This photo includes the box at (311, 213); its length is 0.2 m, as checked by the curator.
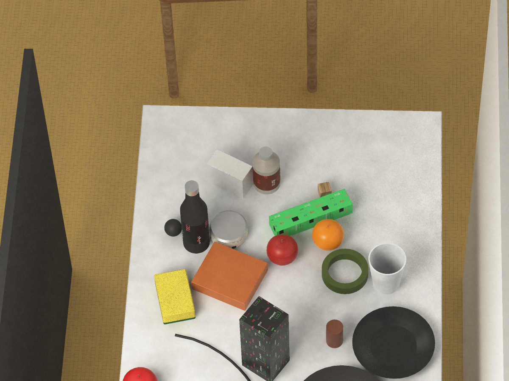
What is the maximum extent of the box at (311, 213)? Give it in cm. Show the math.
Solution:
Physical size ≈ 20.0 cm (your figure)
Answer: 20.0 cm
